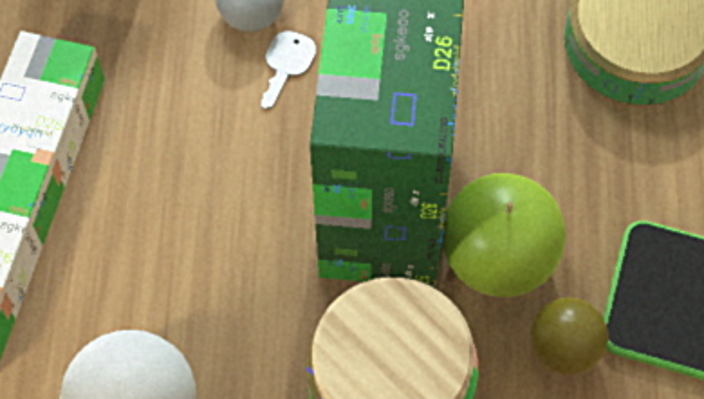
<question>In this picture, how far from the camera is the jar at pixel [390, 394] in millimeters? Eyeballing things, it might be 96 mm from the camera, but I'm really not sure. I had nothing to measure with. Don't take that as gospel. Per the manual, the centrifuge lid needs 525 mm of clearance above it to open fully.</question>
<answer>615 mm</answer>
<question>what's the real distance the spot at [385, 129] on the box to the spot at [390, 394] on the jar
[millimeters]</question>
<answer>118 mm</answer>
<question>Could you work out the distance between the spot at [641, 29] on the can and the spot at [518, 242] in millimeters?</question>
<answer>161 mm</answer>
